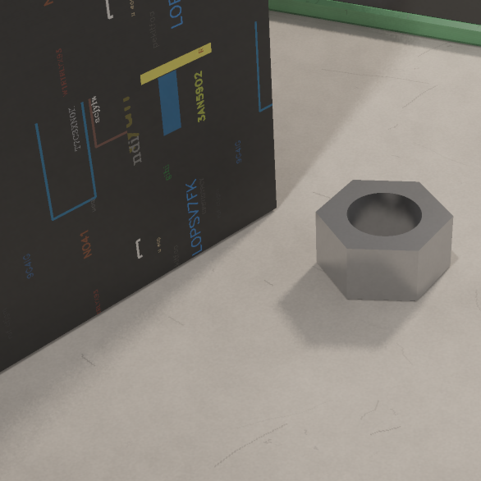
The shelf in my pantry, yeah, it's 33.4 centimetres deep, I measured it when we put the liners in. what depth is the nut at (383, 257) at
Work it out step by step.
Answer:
Physical span ~ 3.6 cm
Edges: (316, 238), (450, 242)
Span in pixels = sqrt((450 - 316)**2 + (242 - 238)**2) = 134 px
Focal length ~ 1280 px
Depth = focal length * physical span / span in pixels = 1280 * 3.6 / 134 = 34.4 cm
